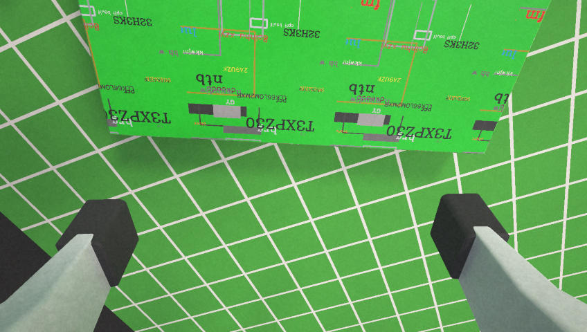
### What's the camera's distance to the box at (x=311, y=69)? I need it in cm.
15.5

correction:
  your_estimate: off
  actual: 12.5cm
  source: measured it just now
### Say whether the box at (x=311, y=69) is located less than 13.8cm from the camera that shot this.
yes

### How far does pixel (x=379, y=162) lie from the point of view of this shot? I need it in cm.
17.2

